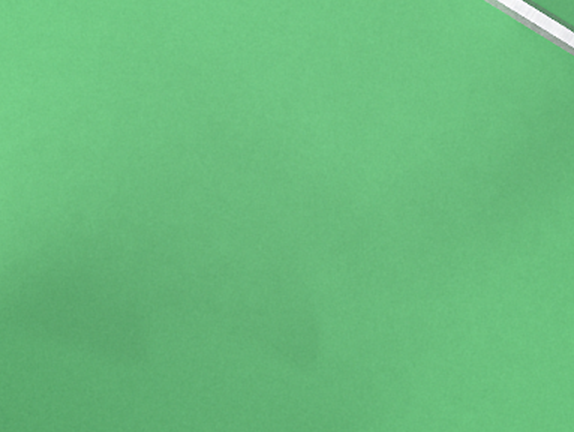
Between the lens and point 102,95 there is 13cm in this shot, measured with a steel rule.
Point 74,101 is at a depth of 13.1cm.
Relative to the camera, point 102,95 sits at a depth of 13cm.
